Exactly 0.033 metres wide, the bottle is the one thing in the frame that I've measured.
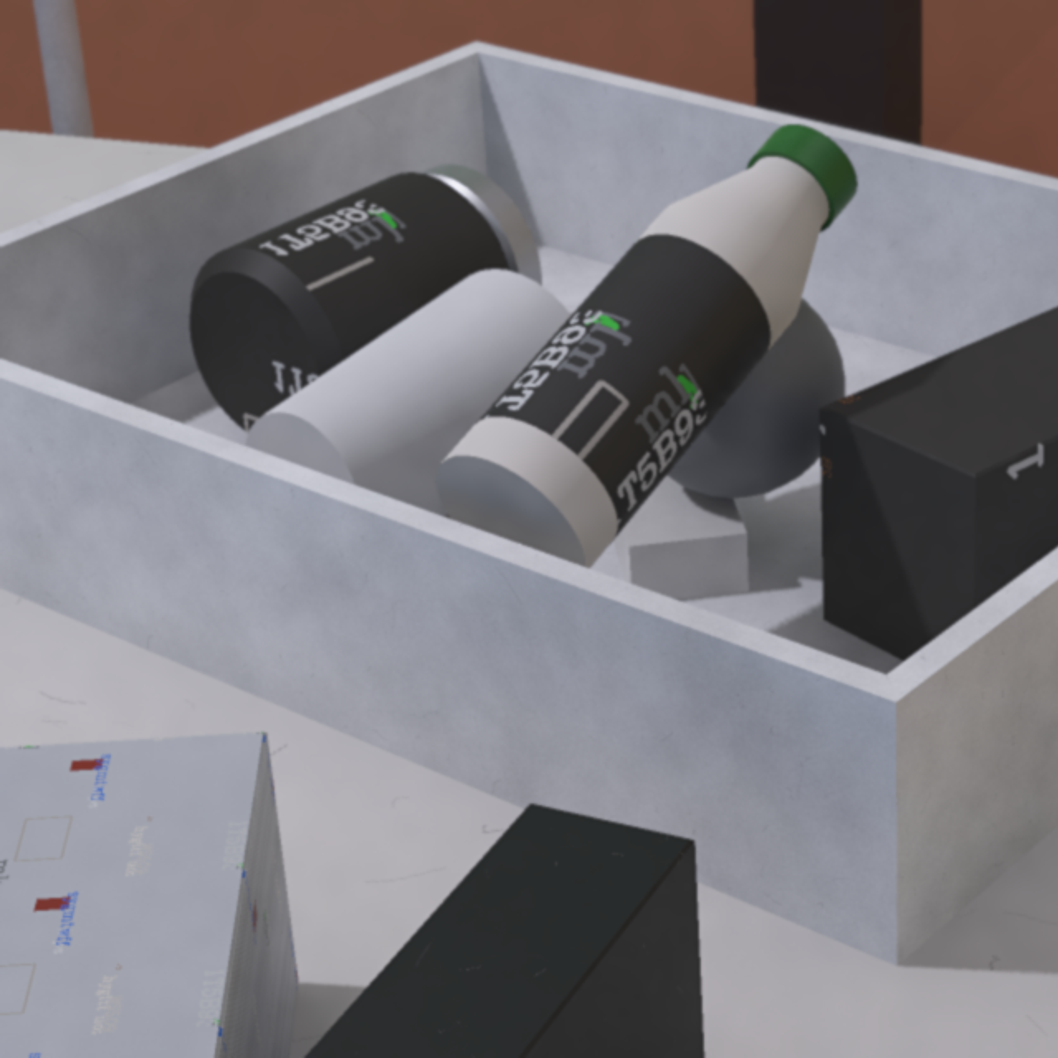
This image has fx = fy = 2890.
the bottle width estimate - 0.033 metres
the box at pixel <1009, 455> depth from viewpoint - 0.559 metres
